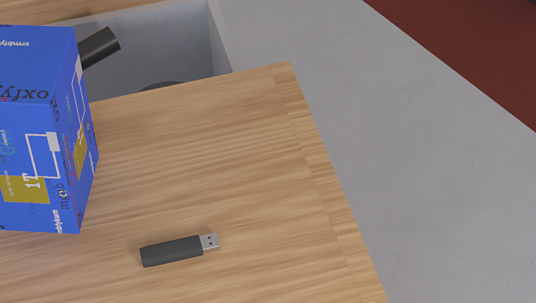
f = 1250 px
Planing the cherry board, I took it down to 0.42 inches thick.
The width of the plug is 0.6 inches.
